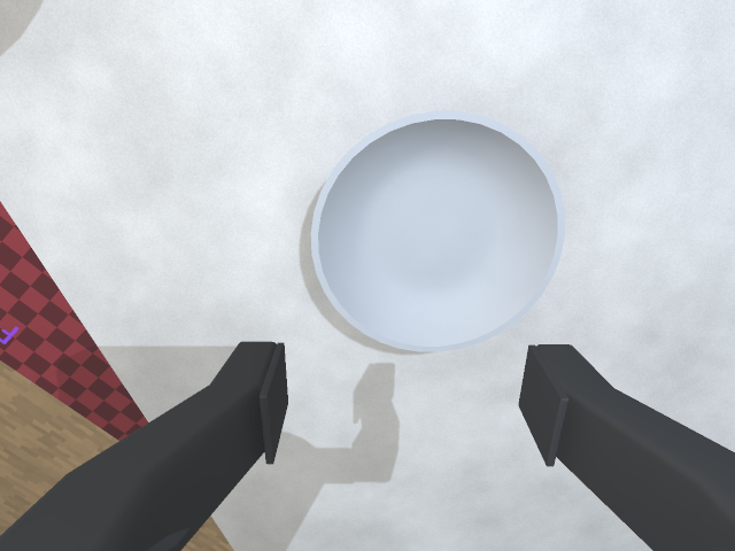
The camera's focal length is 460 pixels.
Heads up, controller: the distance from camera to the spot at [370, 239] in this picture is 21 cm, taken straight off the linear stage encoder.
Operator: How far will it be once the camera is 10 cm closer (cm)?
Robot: 11 cm
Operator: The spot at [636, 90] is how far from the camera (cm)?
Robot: about 18.9 cm
